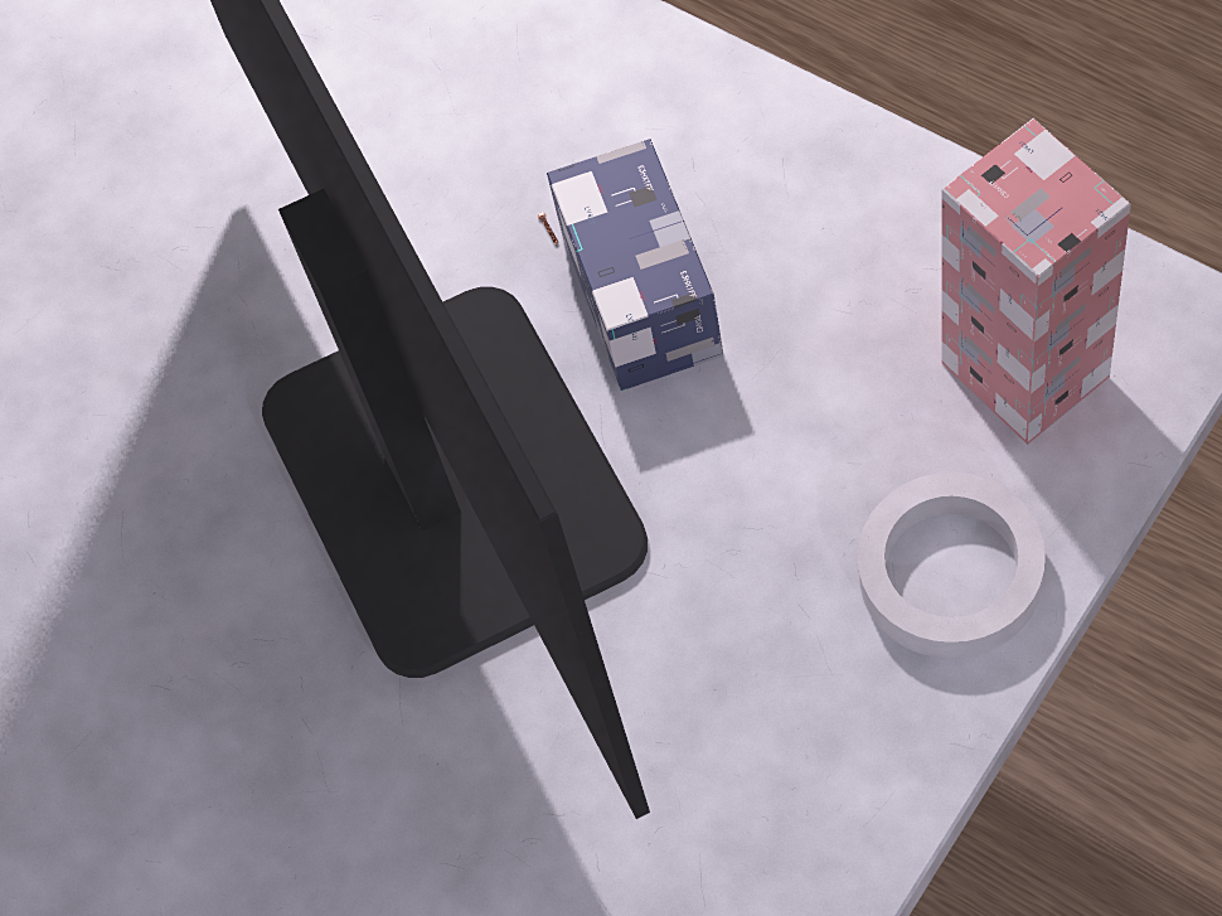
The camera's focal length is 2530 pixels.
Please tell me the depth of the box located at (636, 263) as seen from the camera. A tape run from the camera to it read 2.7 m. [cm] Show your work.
Depth ≈ 270.0 cm (from the question)
So the depth is 270.0 cm.
